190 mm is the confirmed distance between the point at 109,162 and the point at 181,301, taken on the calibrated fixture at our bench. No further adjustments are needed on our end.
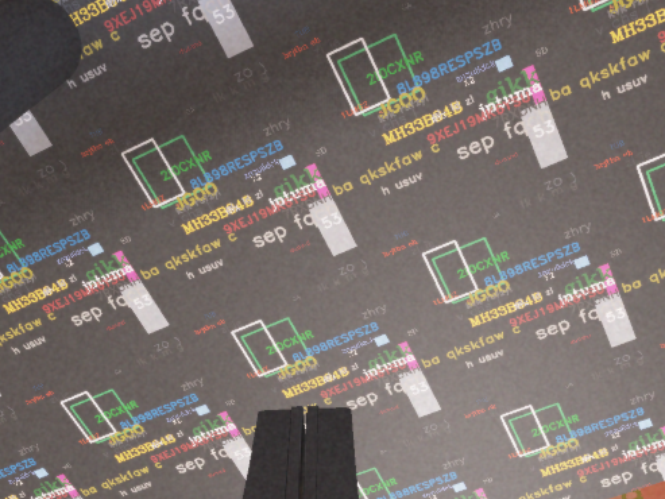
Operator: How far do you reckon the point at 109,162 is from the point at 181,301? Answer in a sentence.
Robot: No need to estimate: it's 190 mm.
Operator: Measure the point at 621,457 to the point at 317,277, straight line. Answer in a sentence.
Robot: It comes to 478 mm.
